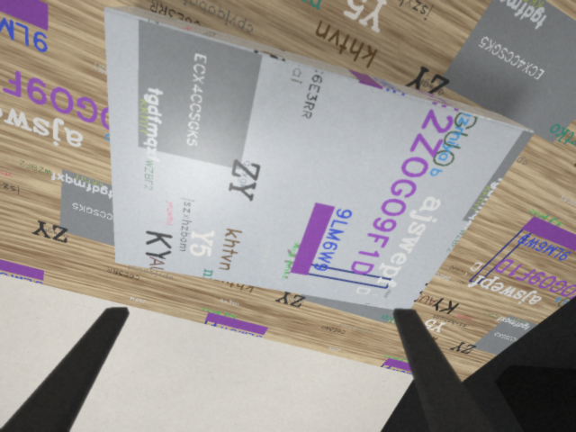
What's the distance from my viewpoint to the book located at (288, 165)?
about 0.179m
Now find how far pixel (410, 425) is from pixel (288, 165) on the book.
about 2.543m
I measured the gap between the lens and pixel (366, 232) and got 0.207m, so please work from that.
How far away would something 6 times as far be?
1.242m
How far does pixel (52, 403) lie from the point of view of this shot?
about 0.081m
